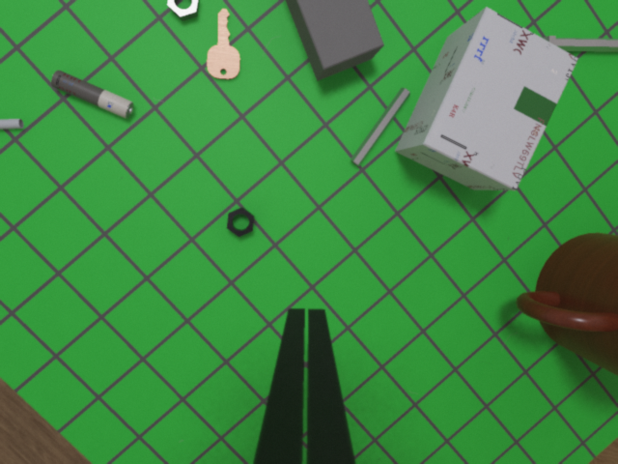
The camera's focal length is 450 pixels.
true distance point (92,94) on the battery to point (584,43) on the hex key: 12.1 in
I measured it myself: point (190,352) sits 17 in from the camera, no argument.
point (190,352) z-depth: 17 in
